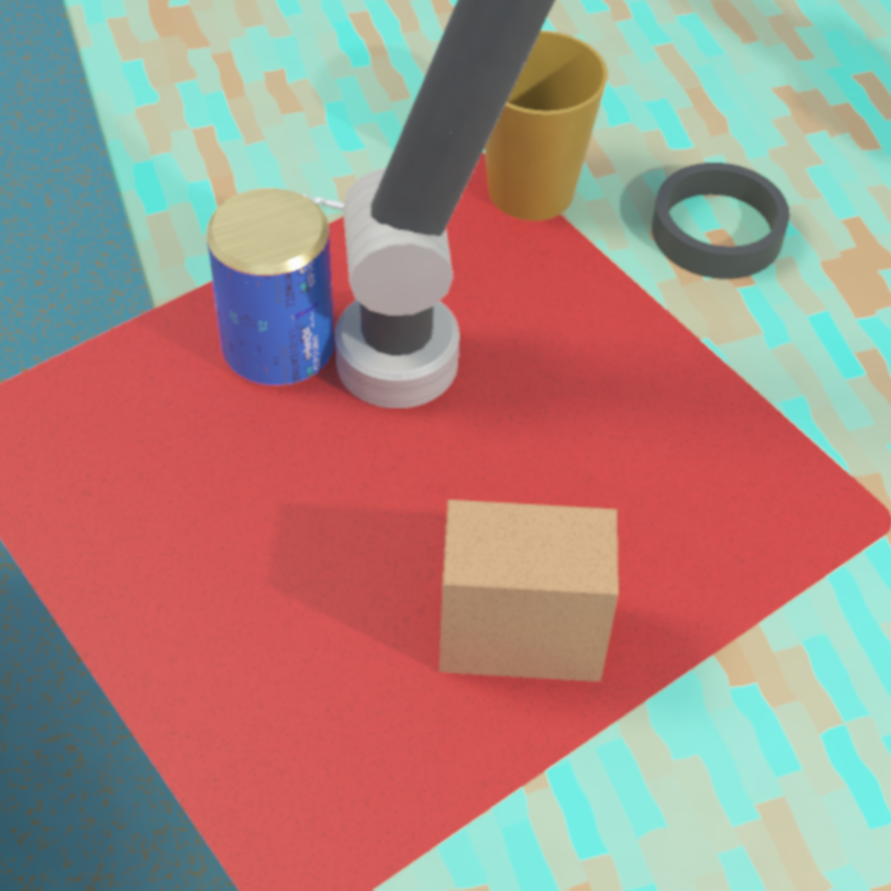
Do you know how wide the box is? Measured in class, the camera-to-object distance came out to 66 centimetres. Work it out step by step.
Depth ≈ 66.0 cm (as stated)
Opposite edges: (442, 586), (616, 595)
Apparent span = √((616 − 442)² + (595 − 586)²) = 174 px
Focal length ≈ 1550 px
Physical span = depth × apparent span / focal length = 66.0 × 174 / 1550 = 7.4 cm
